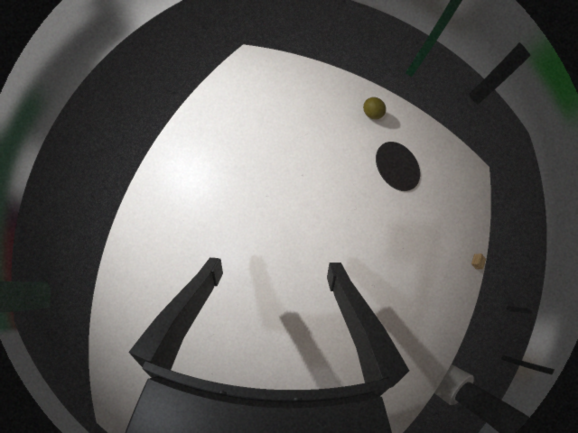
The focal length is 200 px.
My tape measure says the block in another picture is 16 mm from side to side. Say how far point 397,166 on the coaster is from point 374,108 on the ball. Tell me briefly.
Just about 108 mm.

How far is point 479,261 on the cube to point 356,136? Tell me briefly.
roughly 349 mm

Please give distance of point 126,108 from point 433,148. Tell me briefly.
Roughly 2276 mm in a straight line.

